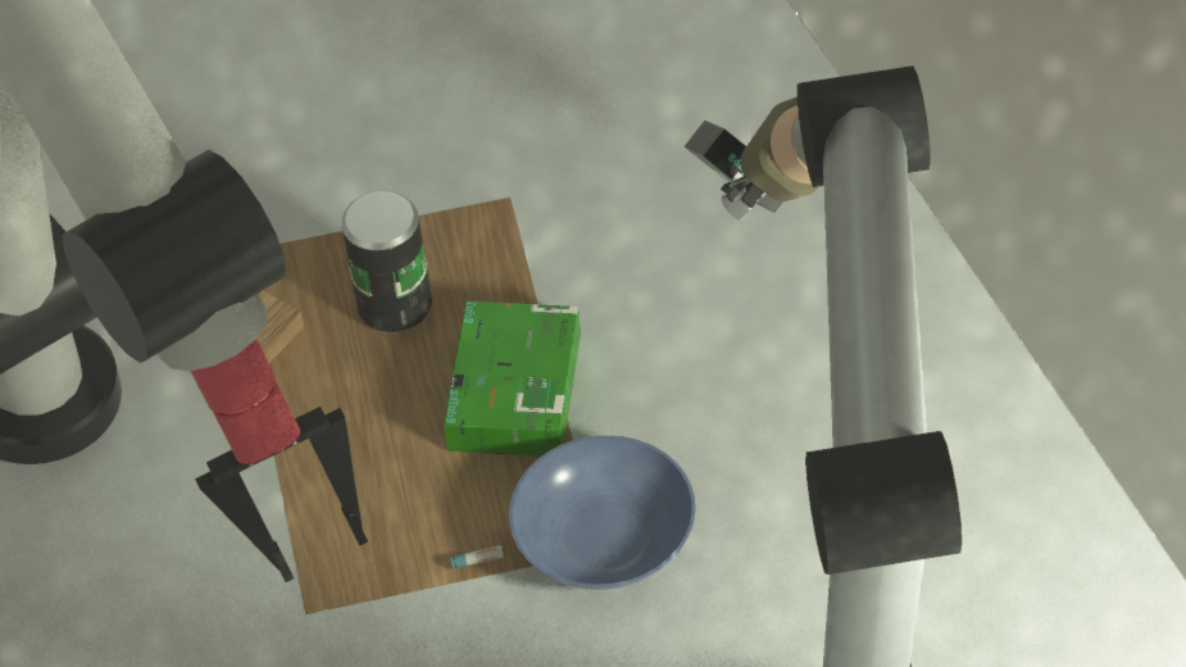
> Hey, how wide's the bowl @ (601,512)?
0.15 m
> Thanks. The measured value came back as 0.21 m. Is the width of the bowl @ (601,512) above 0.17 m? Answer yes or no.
yes
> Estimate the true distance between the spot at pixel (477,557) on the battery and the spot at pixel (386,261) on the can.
0.37 m
